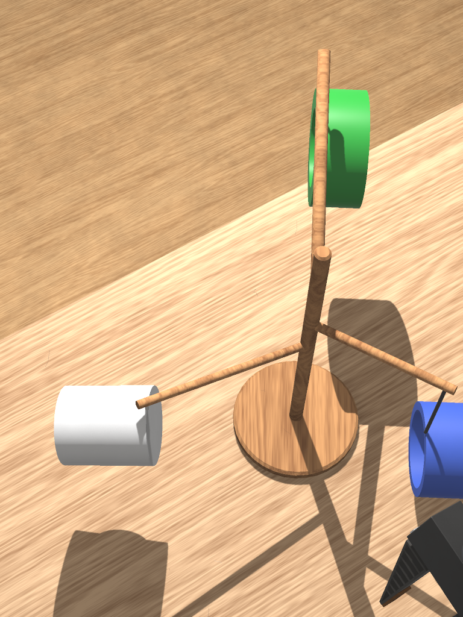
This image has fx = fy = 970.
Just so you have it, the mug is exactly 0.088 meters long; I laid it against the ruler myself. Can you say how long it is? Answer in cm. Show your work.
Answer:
Actual span = 8.8 cm (as stated)
So the length is 8.8 cm.
